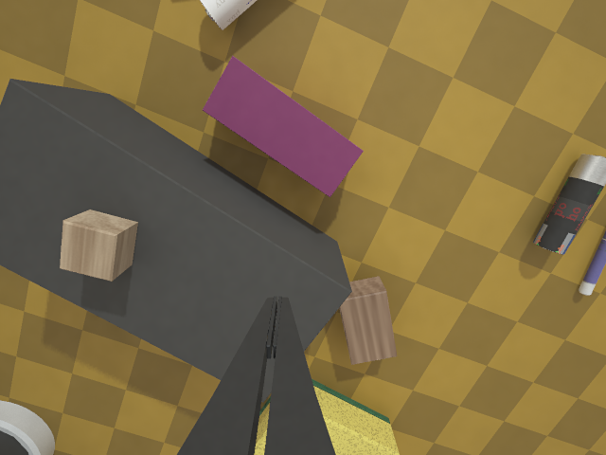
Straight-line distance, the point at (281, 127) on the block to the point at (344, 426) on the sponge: 23.7 cm.
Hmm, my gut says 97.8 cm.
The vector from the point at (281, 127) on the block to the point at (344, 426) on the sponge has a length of 23.7 cm.
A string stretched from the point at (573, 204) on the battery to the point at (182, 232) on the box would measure 25.9 cm.
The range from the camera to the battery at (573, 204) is 23.1 cm.
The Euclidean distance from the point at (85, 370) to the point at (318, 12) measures 34.4 cm.
